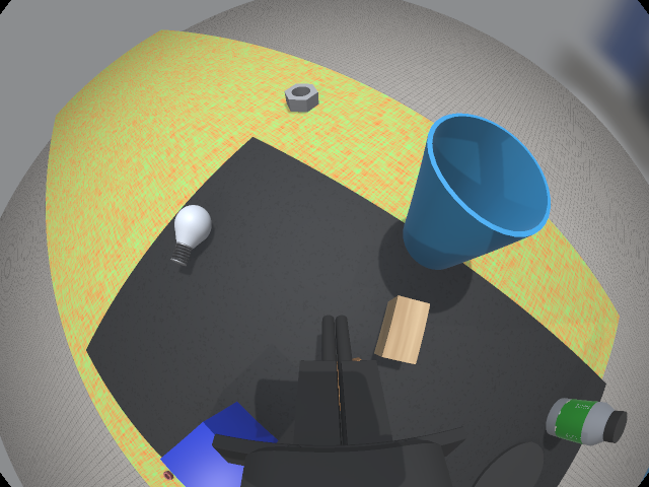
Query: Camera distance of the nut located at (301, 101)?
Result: 26.8 cm
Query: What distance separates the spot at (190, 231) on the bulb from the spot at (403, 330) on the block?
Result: 18.7 cm
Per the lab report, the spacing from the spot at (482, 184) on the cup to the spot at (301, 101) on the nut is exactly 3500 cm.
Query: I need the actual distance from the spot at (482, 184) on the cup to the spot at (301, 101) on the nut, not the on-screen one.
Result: I think there's been a mix-up: it looks like 22.4 cm, not 3500 cm.
